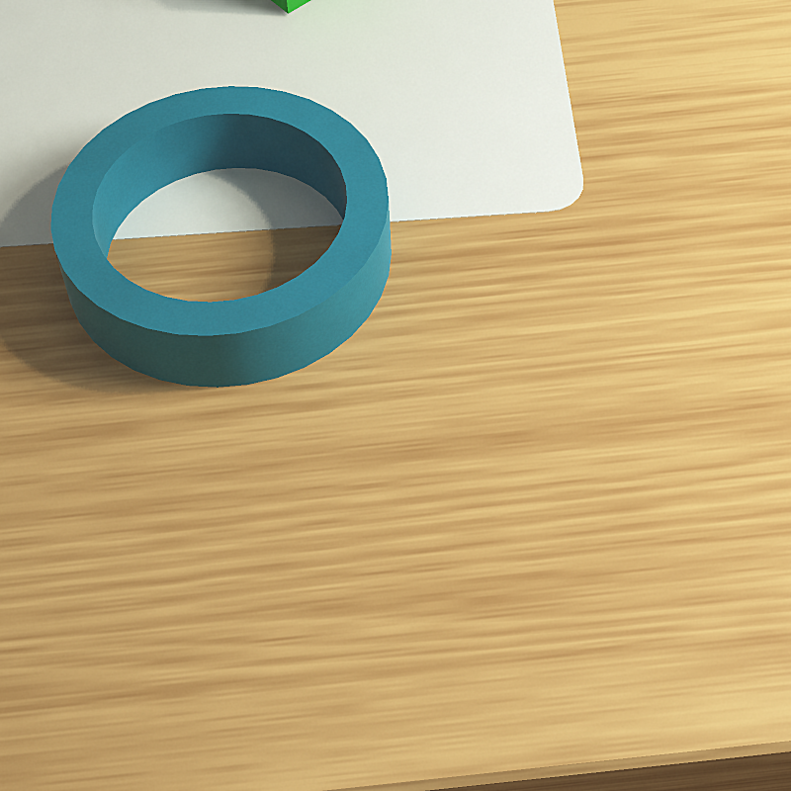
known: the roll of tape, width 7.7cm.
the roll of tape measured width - 7.7cm.
